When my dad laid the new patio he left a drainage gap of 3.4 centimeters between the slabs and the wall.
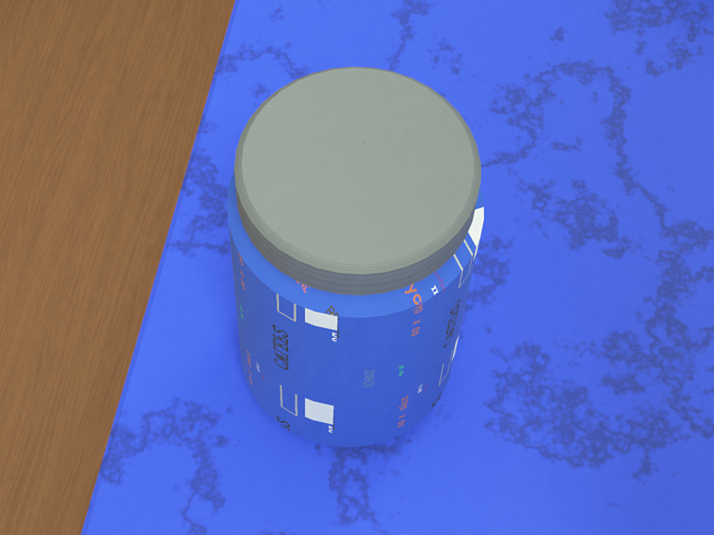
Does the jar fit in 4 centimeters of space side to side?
No
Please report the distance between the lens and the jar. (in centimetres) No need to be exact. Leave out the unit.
34
